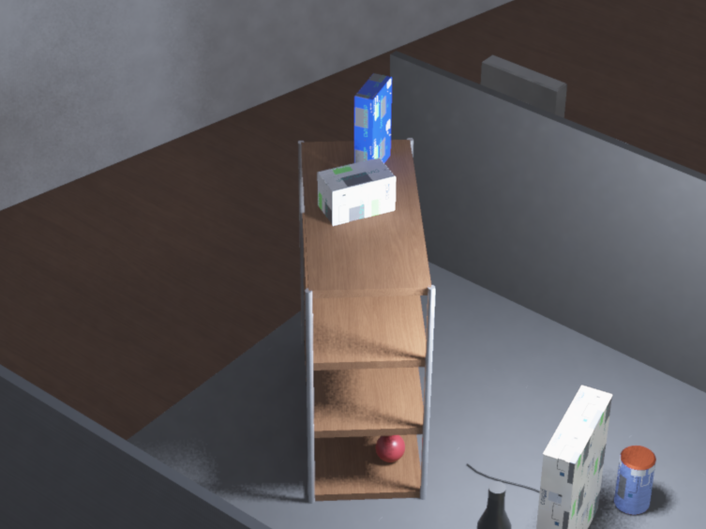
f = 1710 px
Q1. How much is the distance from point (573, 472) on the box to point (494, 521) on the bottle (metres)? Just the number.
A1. 0.16

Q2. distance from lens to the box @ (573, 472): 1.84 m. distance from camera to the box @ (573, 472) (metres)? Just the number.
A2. 1.84

